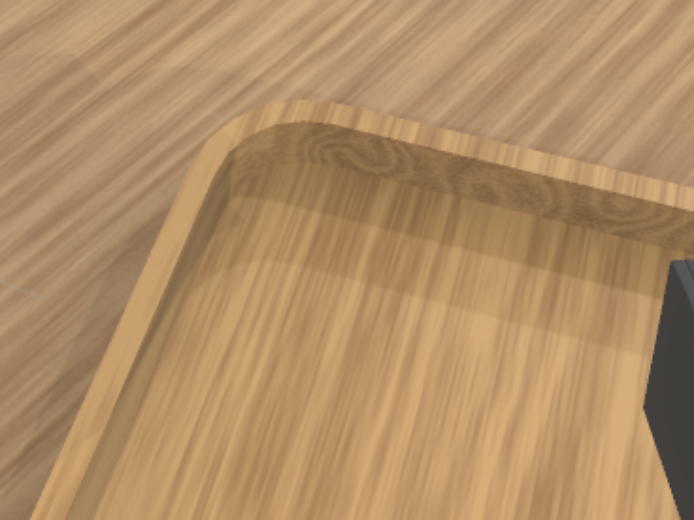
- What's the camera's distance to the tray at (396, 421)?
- About 173 mm
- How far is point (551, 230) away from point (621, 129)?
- About 31 mm
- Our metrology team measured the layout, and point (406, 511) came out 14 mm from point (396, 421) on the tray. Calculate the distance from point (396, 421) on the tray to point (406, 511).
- 14 mm
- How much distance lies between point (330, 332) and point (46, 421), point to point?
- About 47 mm
